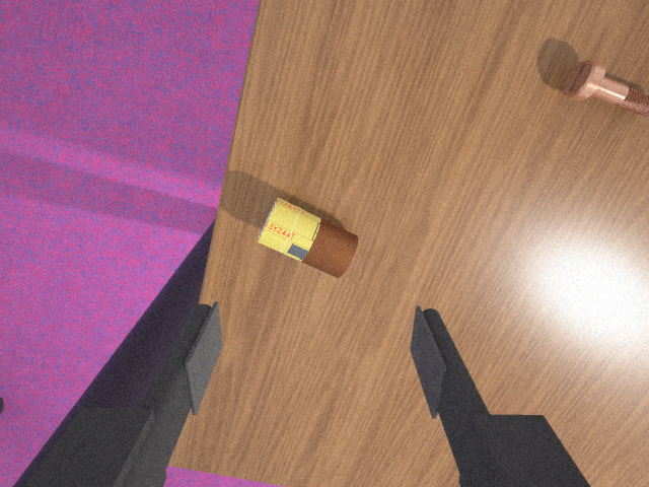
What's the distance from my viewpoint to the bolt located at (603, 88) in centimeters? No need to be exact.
About 22 centimeters.
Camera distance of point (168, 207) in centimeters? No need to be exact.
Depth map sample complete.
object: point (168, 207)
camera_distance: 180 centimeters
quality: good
180 centimeters.
